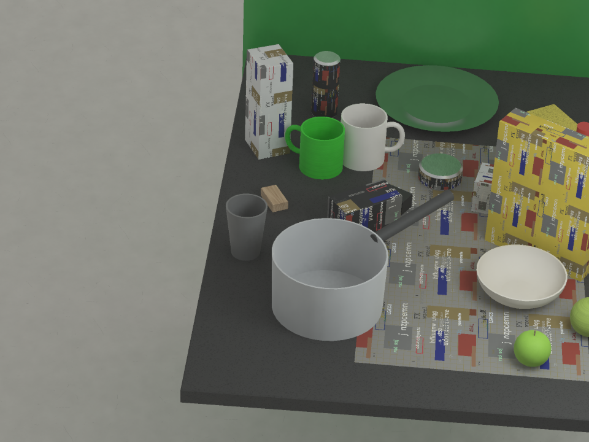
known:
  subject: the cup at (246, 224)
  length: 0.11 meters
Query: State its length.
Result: 0.11 meters
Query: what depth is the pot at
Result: 2.87 meters
